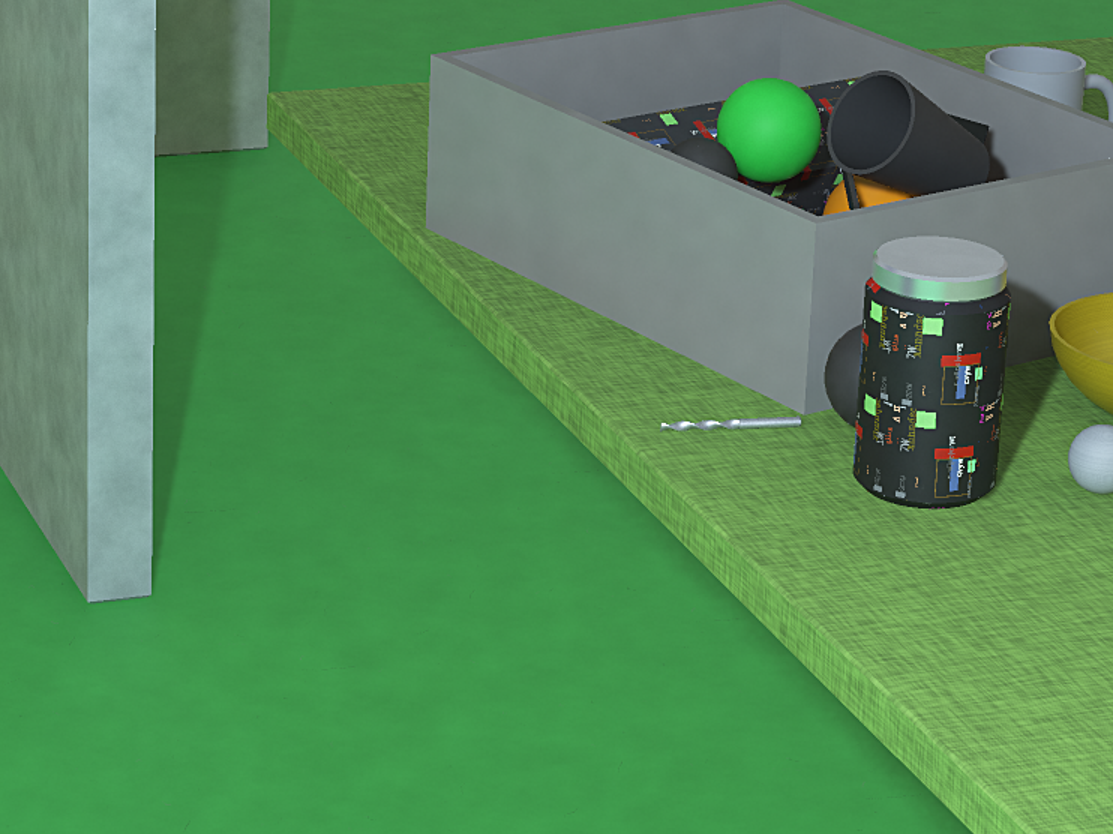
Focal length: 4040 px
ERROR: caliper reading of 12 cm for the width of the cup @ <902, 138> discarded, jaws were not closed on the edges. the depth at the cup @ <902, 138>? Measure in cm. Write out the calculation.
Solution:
True span ≈ 6.1 cm
Opposite edges: (877, 182), (938, 107)
Span in the image = √((938 − 877)² + (182 − 107)²) = 97 px
Depth = focal length × true span ÷ span in the image = 4040 × 6.1 ÷ 97 = 254.1 cm
